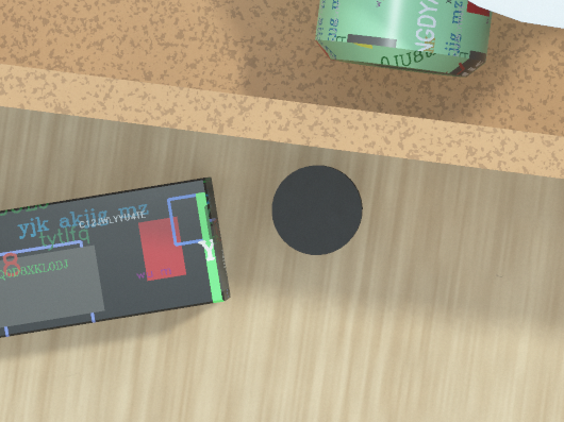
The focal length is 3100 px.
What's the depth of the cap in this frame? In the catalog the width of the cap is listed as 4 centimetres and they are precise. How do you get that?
Actual size = 4.0 cm (from the question)
Opposite edges: (271, 209), (362, 209)
Size in the image = 362 - 271 = 91 px
Distance = focal length * actual size / size in the image = 3100 * 4.0 / 91 = 136.3 cm
